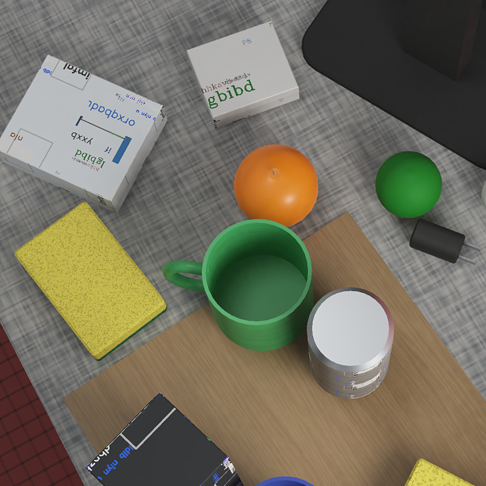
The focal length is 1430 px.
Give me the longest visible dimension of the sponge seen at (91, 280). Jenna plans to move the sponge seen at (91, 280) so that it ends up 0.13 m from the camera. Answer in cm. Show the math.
Distance from the camera ≈ 119.1 cm
Opposite edges: (49, 226), (133, 334)
Size in the image = sqrt((133 - 49)^2 + (334 - 226)^2) = 137 px
Real size = distance from the camera * size in the image / focal length = 119.1 * 137 / 1430 = 11.4 cm
